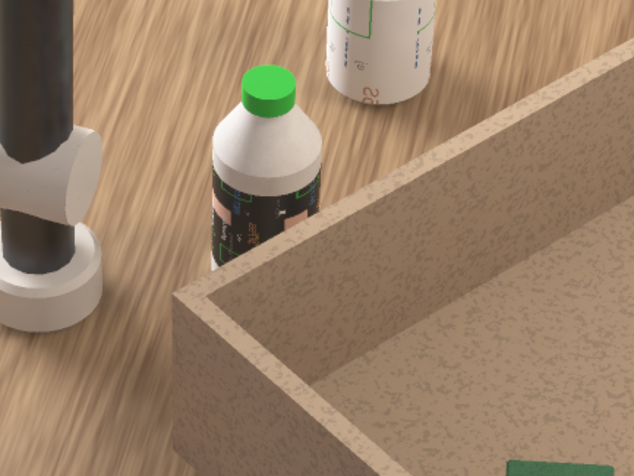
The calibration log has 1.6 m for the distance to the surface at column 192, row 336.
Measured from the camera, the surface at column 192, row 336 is 1.6 m away.
